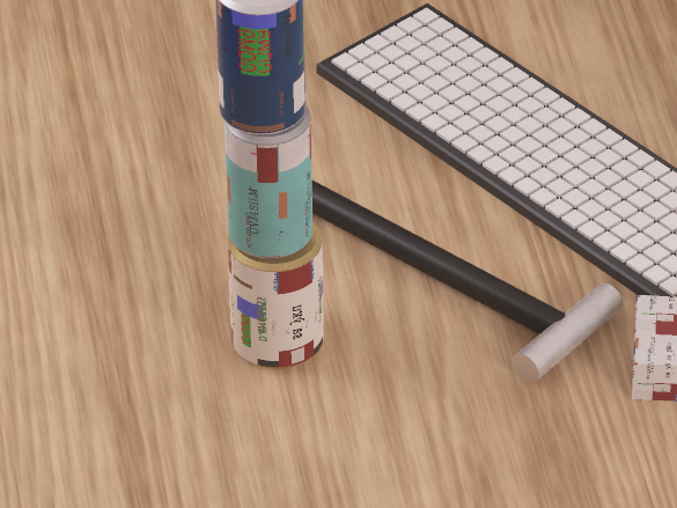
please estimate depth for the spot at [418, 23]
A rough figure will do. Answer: about 3.6 m
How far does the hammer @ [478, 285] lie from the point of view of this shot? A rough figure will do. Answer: about 3.3 m
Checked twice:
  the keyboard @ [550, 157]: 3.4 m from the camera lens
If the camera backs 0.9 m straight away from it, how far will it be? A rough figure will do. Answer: 4.3 m
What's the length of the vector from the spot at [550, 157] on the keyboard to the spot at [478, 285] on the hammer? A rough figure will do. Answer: about 0.2 m
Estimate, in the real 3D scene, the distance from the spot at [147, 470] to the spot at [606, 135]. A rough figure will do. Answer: about 0.5 m
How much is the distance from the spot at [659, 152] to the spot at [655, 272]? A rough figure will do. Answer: about 0.2 m
